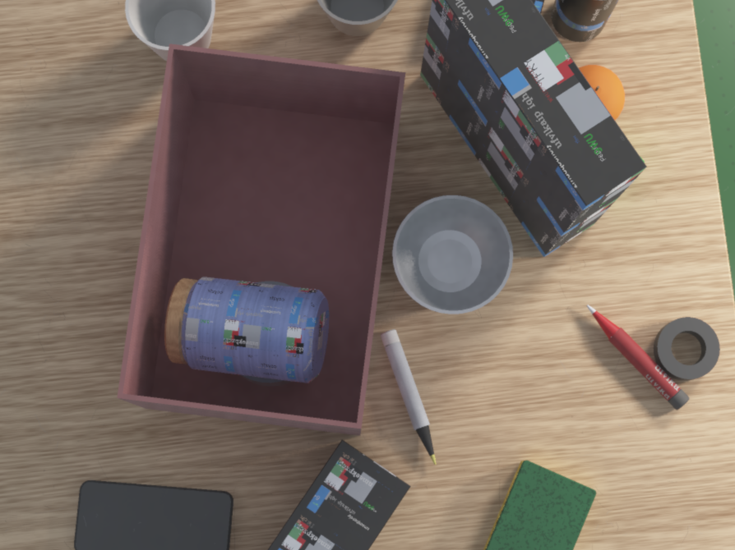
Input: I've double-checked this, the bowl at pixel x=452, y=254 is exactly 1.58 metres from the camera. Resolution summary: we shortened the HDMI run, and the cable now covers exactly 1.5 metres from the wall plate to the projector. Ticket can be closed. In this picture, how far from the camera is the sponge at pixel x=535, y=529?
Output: ~1.52 metres
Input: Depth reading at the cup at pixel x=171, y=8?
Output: ~1.61 metres
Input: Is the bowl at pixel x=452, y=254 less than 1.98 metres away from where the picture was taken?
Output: Yes
